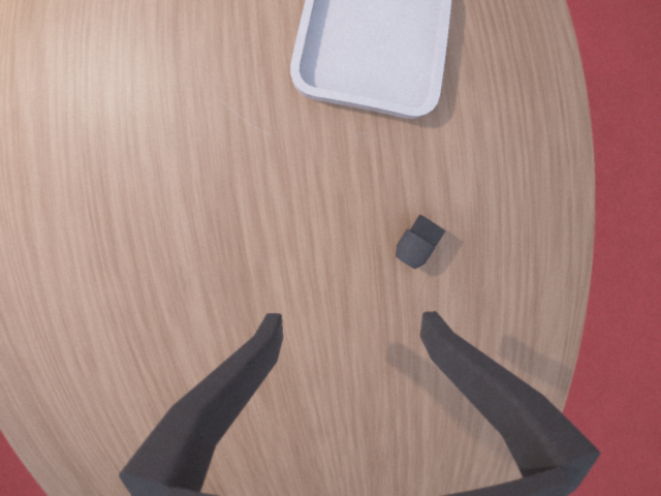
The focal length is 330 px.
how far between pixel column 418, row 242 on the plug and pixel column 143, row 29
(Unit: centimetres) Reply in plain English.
Straight line: 23.3 cm.
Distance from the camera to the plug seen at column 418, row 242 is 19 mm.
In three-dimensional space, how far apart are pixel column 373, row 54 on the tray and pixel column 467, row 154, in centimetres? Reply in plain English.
The distance is about 8.7 cm.
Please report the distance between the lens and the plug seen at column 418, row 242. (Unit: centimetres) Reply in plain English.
I think there's been a mix-up: it looks like 19 cm, not 19 mm.
